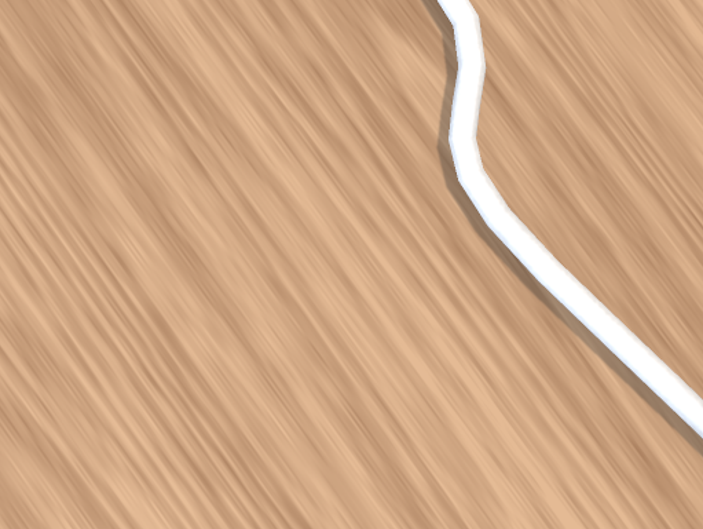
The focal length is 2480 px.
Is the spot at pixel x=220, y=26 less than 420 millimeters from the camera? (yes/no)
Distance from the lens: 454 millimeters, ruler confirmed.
no

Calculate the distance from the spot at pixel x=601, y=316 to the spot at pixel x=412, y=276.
35 millimeters

